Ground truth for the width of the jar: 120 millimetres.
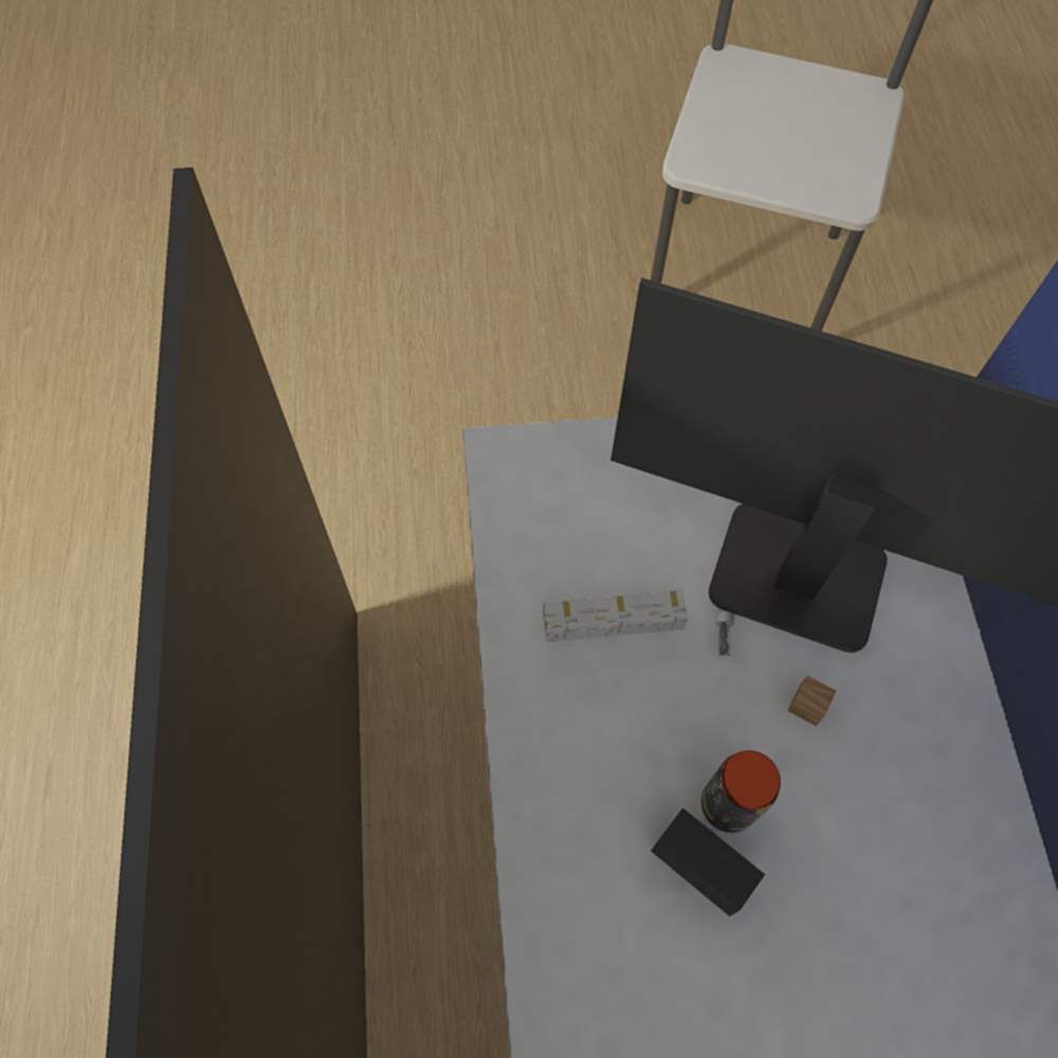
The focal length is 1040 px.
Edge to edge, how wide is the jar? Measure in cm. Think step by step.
True size ≈ 12.0 cm (as stated)
So the width is 12.0 cm.
